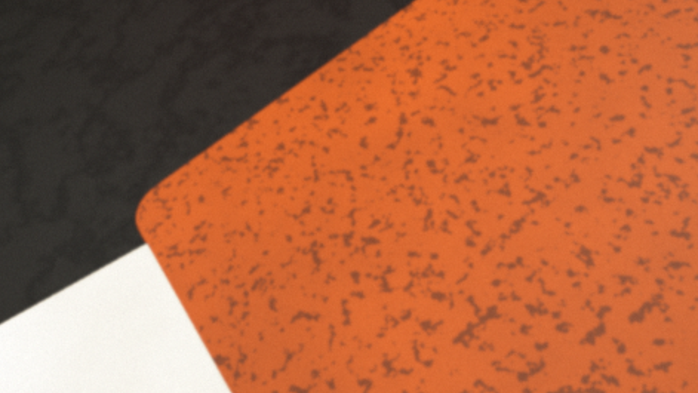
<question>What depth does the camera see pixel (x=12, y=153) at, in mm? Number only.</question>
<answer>1372</answer>
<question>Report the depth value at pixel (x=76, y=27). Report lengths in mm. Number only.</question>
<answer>1637</answer>
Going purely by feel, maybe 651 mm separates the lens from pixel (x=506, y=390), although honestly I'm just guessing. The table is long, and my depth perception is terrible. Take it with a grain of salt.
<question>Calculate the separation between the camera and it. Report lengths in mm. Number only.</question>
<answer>139</answer>
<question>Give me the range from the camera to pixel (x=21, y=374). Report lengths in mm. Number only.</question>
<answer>176</answer>
